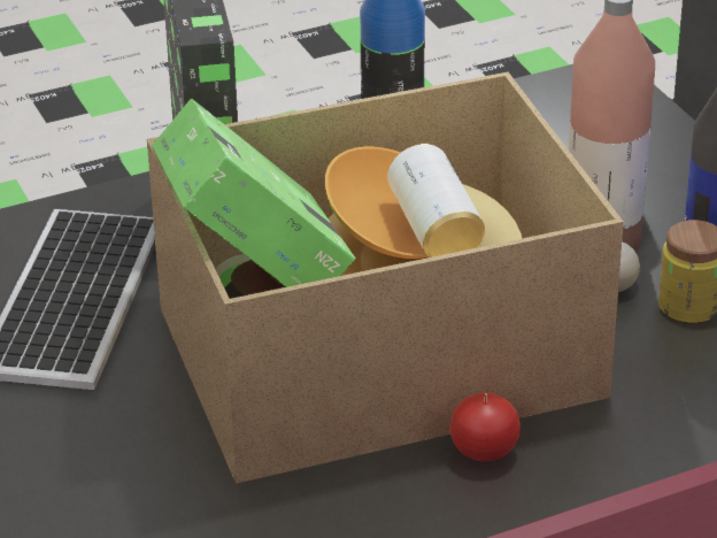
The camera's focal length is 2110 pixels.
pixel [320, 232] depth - 6.6 ft
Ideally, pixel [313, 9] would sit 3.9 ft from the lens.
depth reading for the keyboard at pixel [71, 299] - 7.5 ft
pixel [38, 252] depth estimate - 7.8 ft
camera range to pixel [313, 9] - 13.6 ft
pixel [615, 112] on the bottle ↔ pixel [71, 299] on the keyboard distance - 2 ft
